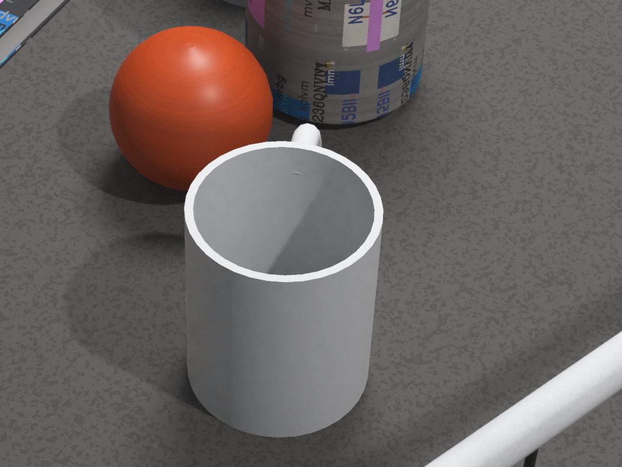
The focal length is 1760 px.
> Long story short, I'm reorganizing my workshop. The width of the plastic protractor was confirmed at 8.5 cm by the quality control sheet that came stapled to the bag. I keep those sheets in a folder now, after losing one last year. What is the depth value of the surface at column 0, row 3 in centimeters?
~78.5 cm.
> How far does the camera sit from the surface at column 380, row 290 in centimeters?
~69.5 cm.
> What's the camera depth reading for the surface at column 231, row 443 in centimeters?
~63.9 cm.
